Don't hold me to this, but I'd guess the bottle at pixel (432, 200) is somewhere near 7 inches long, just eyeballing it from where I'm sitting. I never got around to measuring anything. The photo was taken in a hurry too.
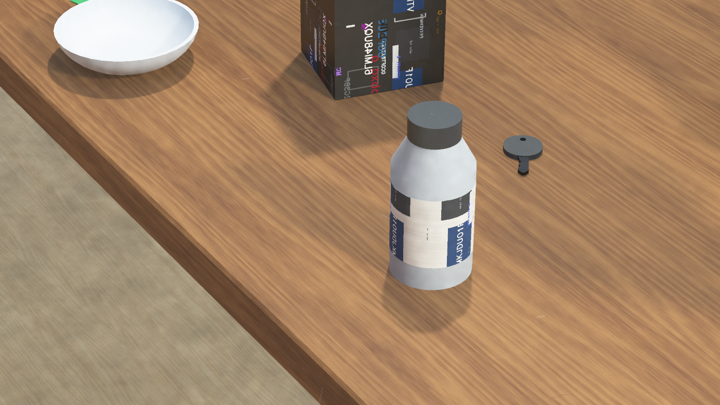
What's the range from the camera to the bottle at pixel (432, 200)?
39.3 inches
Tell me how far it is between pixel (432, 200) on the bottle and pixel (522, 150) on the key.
6.5 inches
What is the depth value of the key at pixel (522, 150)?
45.2 inches
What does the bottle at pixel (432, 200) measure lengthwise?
4.2 inches
